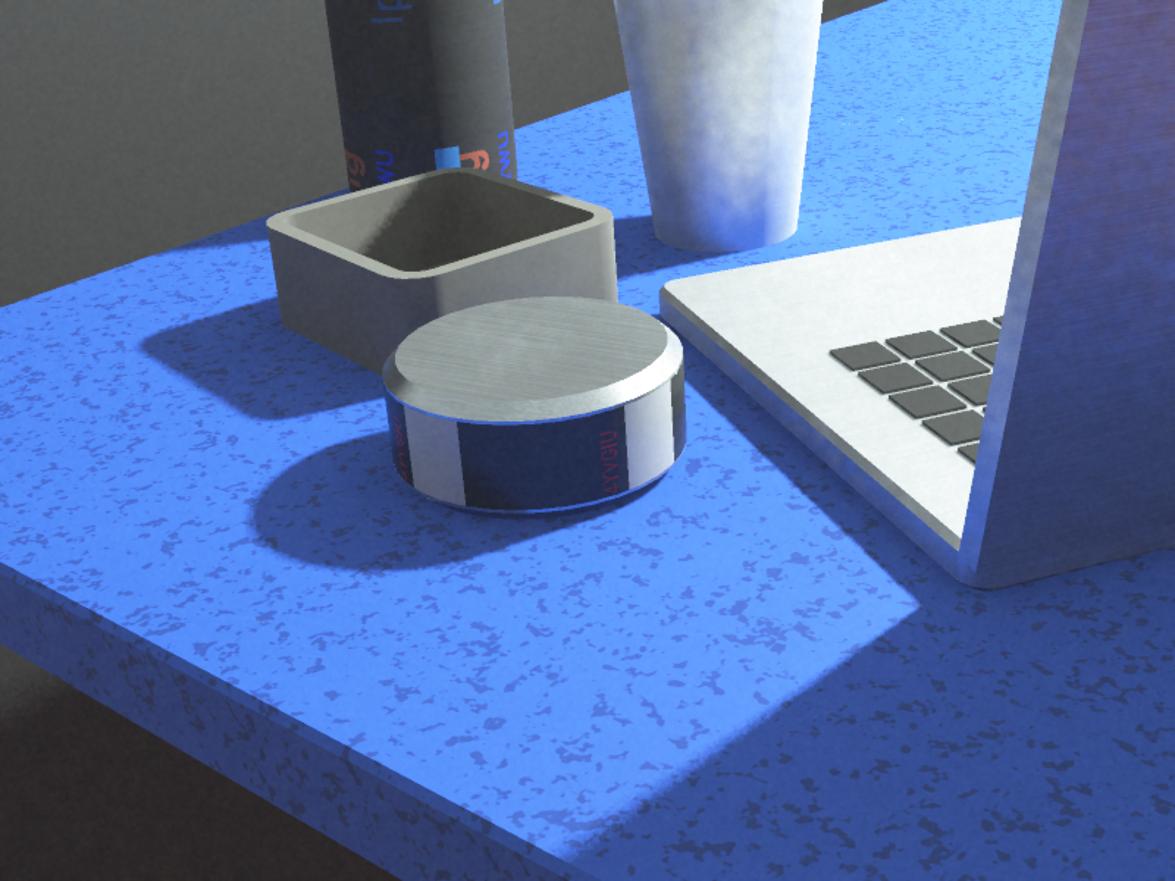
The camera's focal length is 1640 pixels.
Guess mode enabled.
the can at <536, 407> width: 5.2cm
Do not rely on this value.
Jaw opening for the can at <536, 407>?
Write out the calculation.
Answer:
Depth: about 45.1 cm
Opposite edges: (388, 418), (684, 397)
Size in pixels = sqrt((684 - 388)^2 + (418 - 397)^2) = 297 px
Real size = depth * size in pixels / focal length = 45.1 * 297 / 1640 = 8.2 cm
